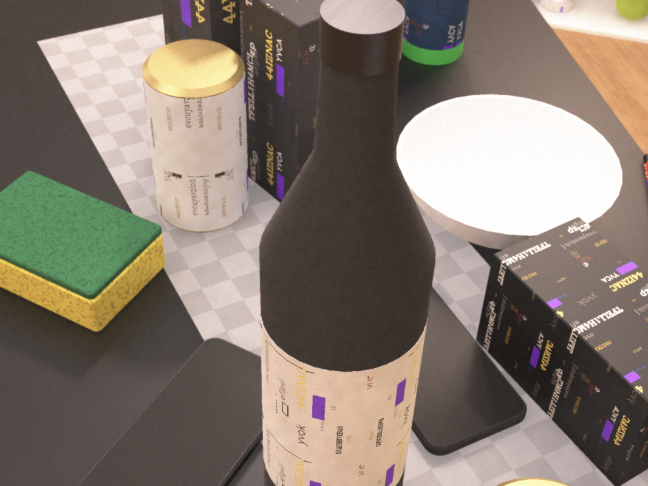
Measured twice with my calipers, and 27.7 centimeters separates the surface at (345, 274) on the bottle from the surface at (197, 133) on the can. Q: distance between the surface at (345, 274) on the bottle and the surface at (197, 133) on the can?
27.7 centimeters.
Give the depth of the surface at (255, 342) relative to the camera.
63.1 centimeters.
